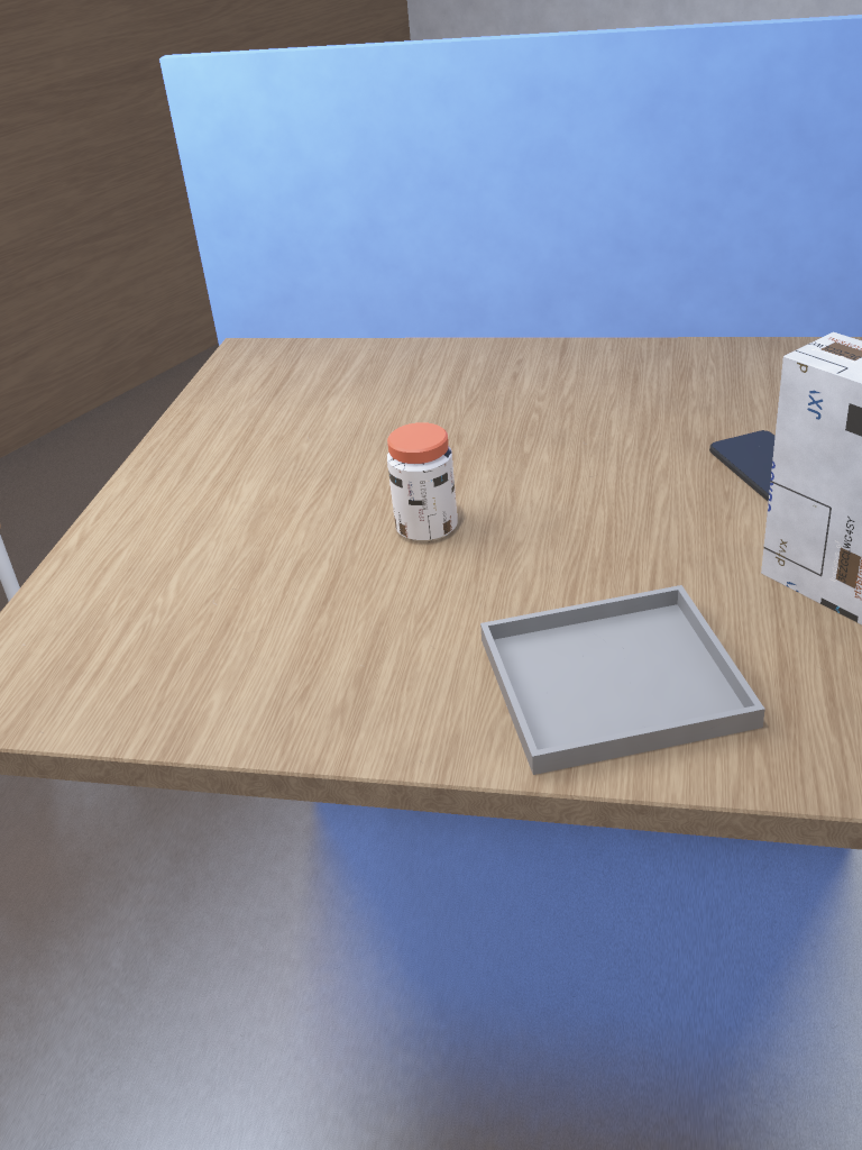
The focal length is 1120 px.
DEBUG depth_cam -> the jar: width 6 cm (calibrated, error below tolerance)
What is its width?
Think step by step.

True size = 6.0 cm, as given
There's nothing to calculate: the width is 6.0 cm.
